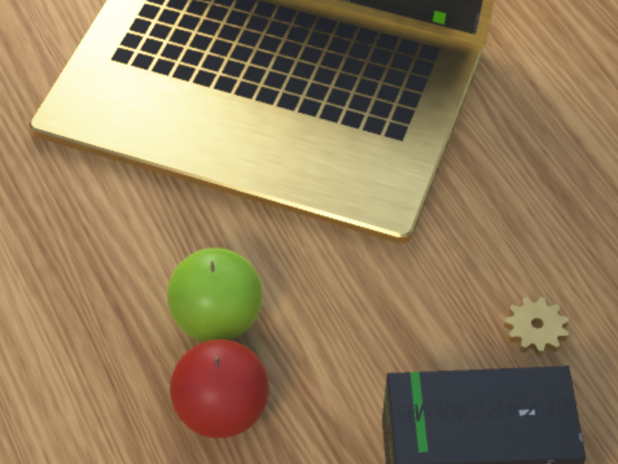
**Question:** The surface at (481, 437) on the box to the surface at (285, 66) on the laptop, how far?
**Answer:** Estimated: 40.9 centimetres.

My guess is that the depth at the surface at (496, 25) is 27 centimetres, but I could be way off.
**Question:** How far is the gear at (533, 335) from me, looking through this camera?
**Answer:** Maybe 101.2 centimetres.

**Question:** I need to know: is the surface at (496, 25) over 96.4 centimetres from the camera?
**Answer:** Yes

